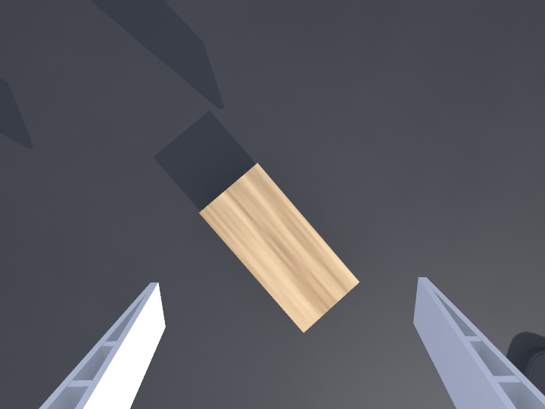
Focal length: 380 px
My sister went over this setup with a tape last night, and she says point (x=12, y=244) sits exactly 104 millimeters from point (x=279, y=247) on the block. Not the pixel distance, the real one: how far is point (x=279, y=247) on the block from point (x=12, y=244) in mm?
104
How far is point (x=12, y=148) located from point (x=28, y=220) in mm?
29
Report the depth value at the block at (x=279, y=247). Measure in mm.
139
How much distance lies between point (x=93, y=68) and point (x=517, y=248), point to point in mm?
193
